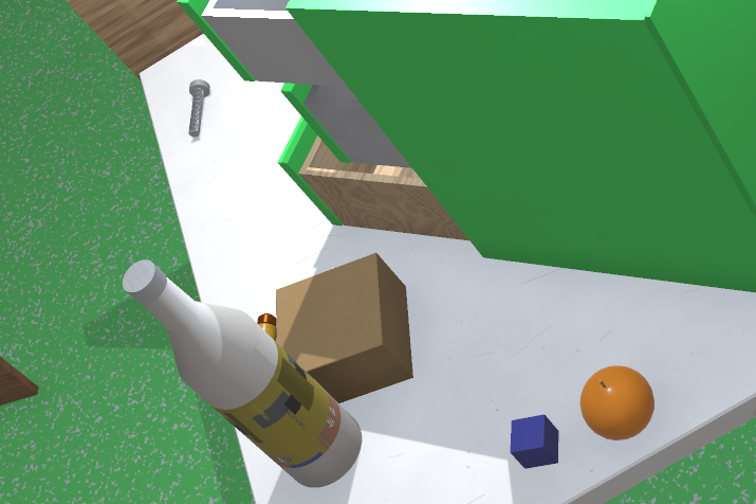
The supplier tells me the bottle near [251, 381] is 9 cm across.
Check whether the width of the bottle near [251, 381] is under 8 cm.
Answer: no
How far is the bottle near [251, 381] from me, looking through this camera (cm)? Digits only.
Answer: 173
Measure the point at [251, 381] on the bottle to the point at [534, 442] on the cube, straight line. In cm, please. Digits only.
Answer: 29
